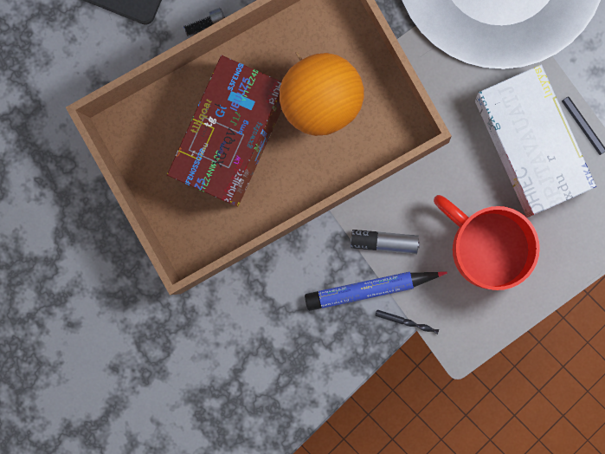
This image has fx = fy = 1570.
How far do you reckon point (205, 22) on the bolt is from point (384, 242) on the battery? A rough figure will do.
0.3 meters
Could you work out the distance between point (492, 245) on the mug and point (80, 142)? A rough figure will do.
0.4 meters
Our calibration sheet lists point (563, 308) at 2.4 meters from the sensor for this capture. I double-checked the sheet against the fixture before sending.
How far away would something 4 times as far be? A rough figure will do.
9.6 meters
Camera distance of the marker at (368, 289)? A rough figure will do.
1.5 meters
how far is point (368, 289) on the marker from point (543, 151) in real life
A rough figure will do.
0.2 meters
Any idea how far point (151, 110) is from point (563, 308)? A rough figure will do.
1.1 meters
